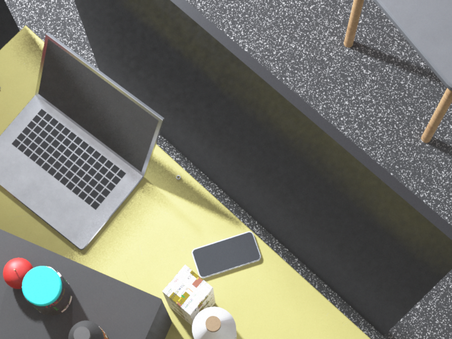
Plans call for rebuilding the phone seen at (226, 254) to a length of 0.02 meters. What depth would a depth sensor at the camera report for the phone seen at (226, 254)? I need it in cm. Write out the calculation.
Real size ≈ 14.5 cm
Opposite edges: (195, 264), (257, 245)
Size in the image = √((257 - 195)² + (264 - 245)²) = 65 px
Focal length ≈ 1030 px
Distance from the camera = focal length · real size / size in the image = 1030 · 14.5 / 65 = 229.8 cm
